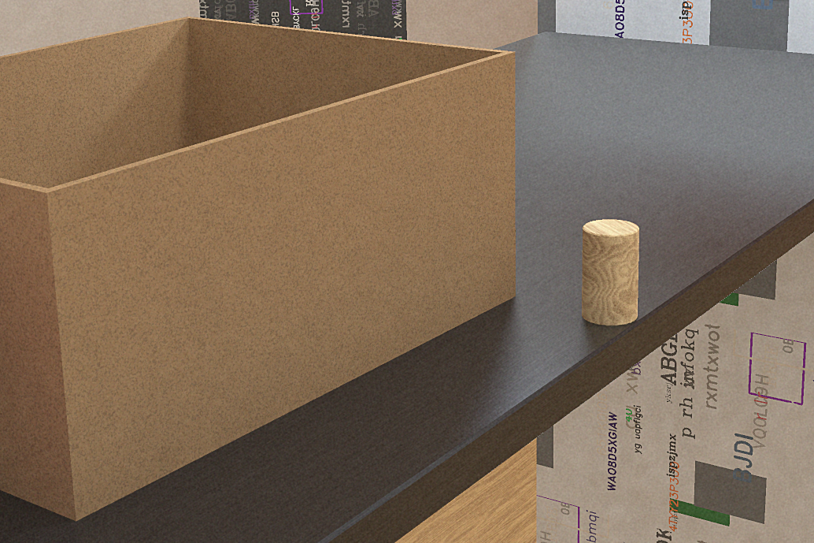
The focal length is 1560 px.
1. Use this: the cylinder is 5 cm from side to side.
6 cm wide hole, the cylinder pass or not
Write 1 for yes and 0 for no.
1
